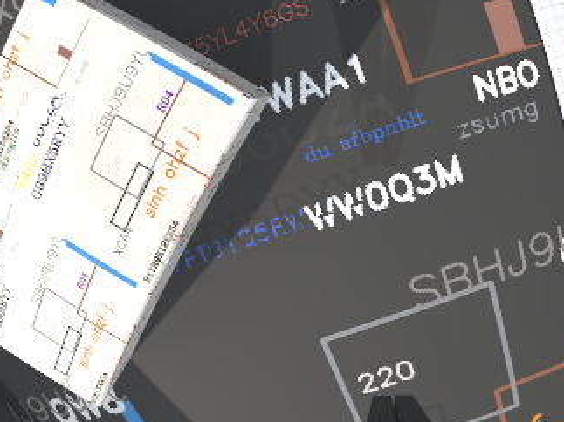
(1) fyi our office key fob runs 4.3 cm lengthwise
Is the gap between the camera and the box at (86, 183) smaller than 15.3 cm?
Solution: yes
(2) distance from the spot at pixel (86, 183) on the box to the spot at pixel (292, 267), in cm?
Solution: approximately 7.5 cm
